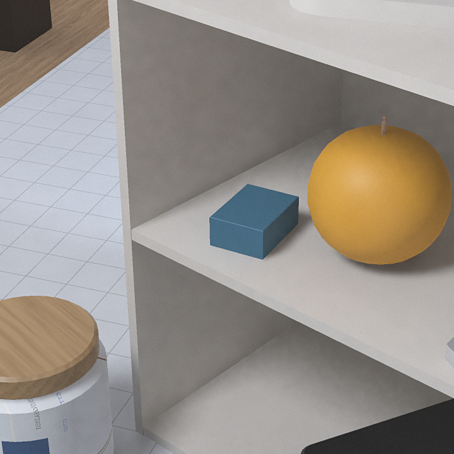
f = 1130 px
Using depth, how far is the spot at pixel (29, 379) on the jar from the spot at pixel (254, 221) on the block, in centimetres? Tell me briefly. Around 14.4 cm, point to point.
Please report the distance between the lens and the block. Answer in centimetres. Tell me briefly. That's 59.7 cm.
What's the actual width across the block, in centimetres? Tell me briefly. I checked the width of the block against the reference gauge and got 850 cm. About 4.3 cm, going by the photo. Is 850 cm a typo?
